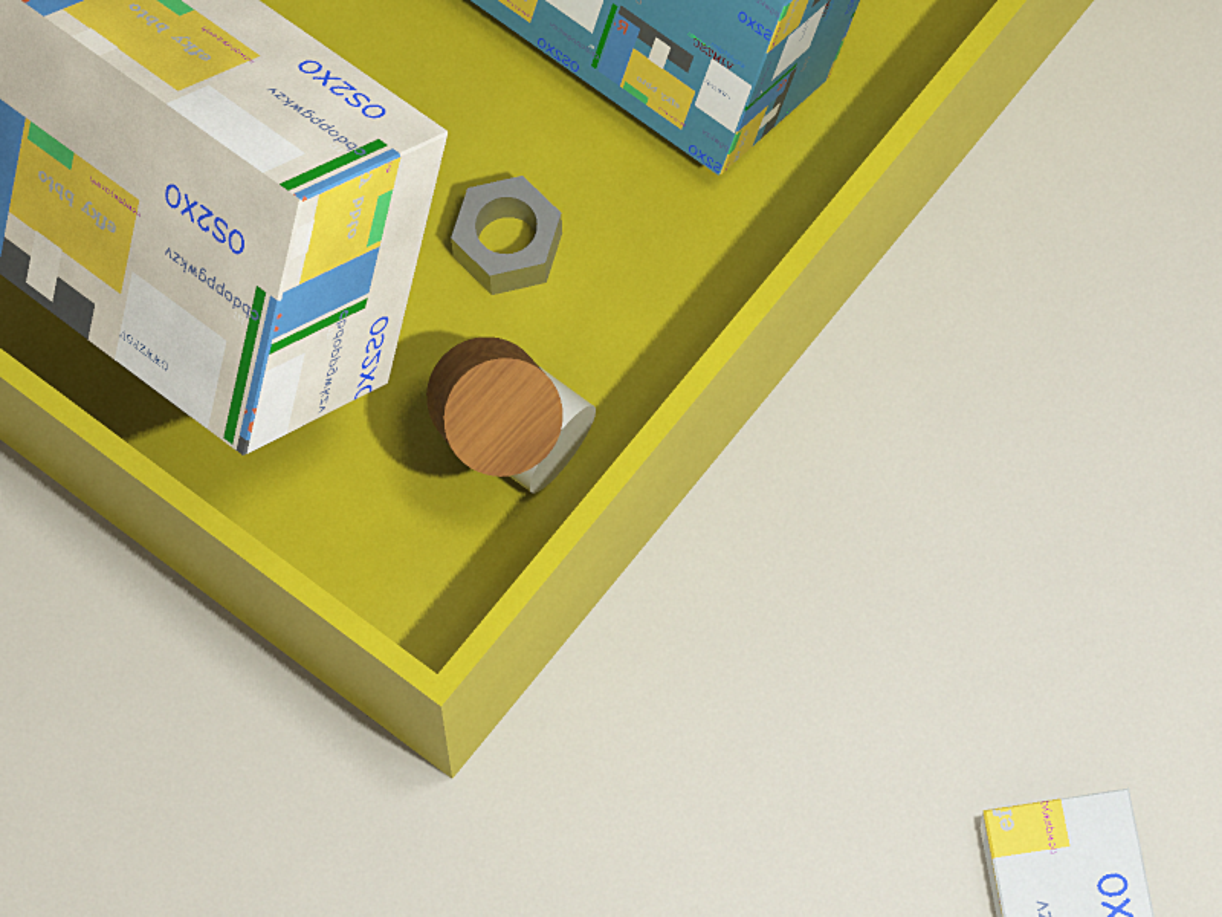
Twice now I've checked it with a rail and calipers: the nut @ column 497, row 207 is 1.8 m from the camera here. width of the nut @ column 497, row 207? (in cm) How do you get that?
Distance from the camera: about 180.0 cm (given)
Endpoints: (453, 247), (561, 222)
Size in pixels = sqrt((561 - 453)^2 + (247 - 222)^2) = 111 px
Focal length: about 5170 px
Real size = distance from the camera * size in pixels / focal length = 180.0 * 111 / 5170 = 3.9 cm
